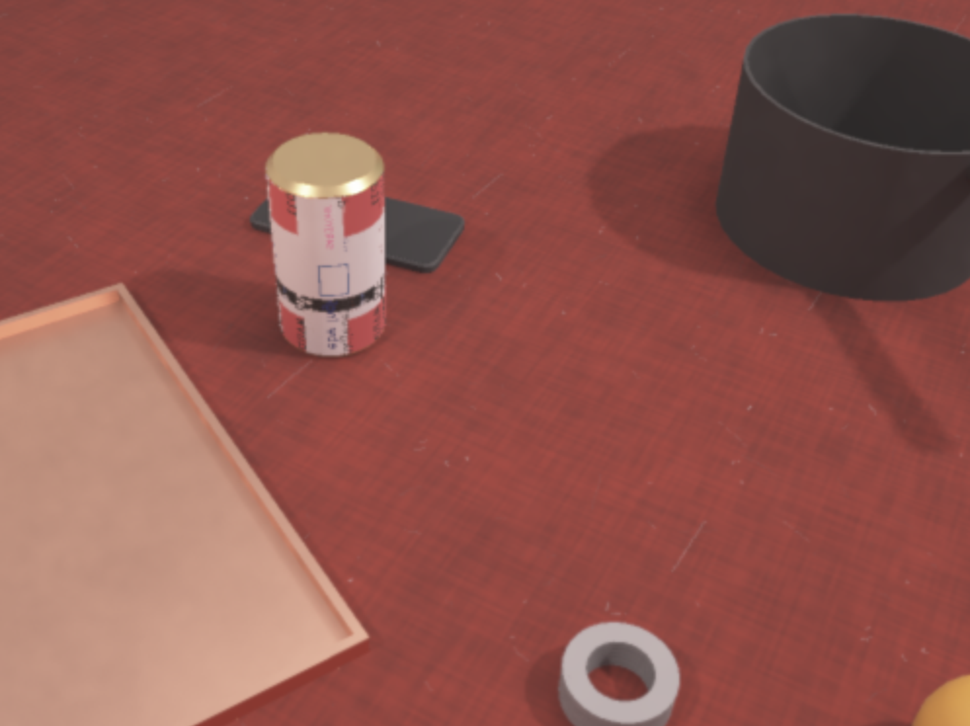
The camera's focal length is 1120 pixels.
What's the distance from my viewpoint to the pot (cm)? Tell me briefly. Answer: I'd say 70.2 cm.
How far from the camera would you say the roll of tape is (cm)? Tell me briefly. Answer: Roughly 49.3 cm from the viewpoint.
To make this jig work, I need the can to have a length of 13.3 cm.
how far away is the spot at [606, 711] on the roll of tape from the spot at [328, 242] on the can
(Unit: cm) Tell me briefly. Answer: About 29.7 cm, straight-line.
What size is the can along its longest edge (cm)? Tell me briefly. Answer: About 13.2 cm, I think.
